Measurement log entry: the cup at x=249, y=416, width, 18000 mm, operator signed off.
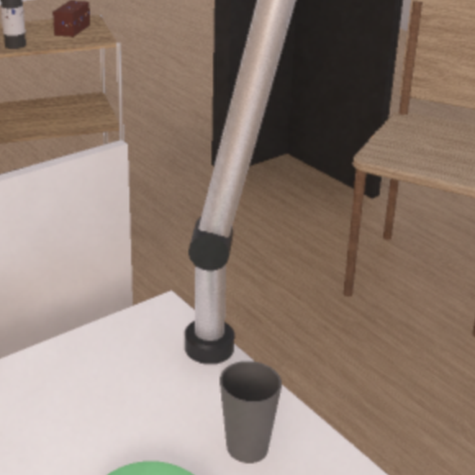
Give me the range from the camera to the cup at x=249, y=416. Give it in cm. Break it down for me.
18000 mm can't be right, so I'll go by the picture.
Physical size ≈ 6.3 cm
Edges: (223, 411), (275, 411)
Apparent size = 275 − 223 = 52 px
Focal length ≈ 830 px
Depth = focal length × physical size ÷ apparent size = 830 × 6.3 ÷ 52 = 100.6 cm
